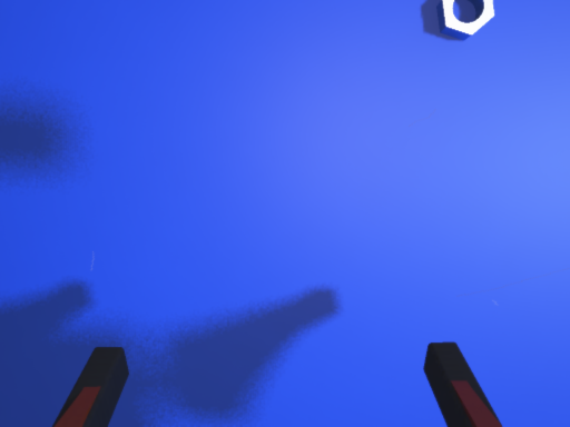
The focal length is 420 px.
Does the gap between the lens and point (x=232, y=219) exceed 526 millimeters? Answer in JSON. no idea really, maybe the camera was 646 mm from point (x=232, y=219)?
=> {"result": false}
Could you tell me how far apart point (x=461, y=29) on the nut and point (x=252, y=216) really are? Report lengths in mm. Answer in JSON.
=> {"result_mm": 102}
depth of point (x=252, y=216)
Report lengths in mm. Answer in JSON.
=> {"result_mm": 171}
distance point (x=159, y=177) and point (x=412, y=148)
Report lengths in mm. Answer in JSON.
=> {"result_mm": 102}
